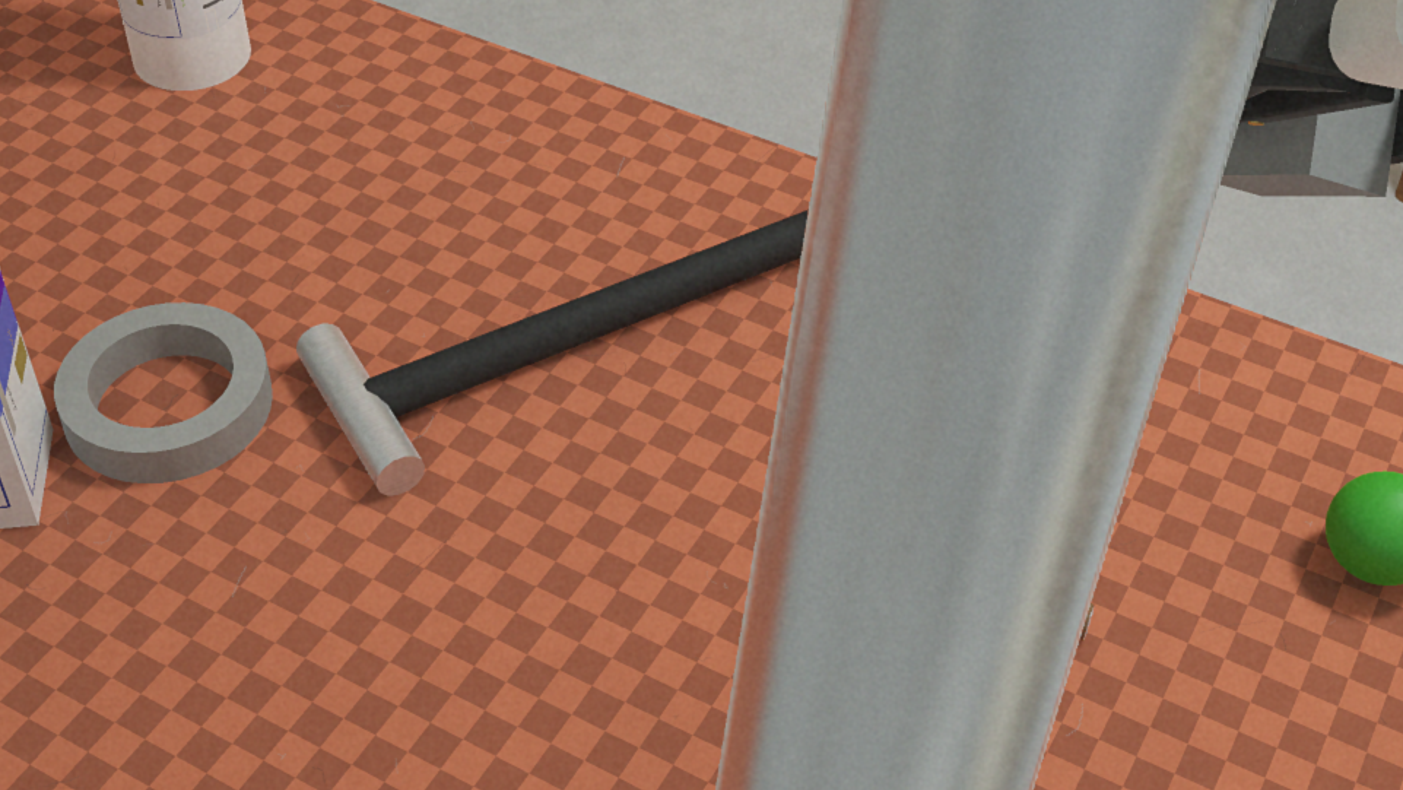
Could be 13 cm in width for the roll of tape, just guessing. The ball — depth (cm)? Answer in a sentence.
The range from the camera to the ball is 89.8 cm.

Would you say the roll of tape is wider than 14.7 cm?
nope

